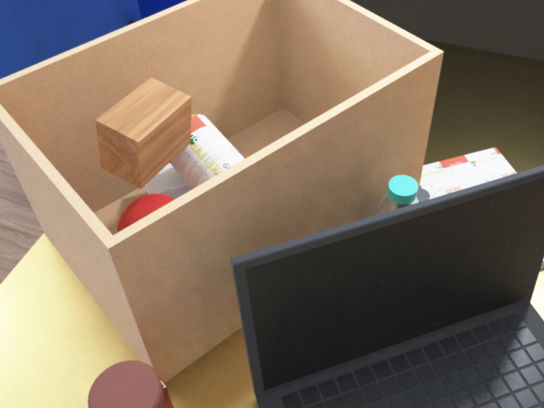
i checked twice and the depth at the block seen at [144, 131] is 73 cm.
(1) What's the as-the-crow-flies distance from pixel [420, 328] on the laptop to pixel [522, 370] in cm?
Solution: The vector from pixel [420, 328] on the laptop to pixel [522, 370] has a length of 12.9 cm.
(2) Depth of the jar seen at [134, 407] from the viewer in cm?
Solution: The camera sees the jar seen at [134, 407] at a depth of 58.4 cm.
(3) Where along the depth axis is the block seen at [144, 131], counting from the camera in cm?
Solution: Relative to the camera, the block seen at [144, 131] sits at a depth of 73 cm.
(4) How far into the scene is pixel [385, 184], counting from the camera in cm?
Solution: Relative to the camera, pixel [385, 184] sits at a depth of 86.1 cm.
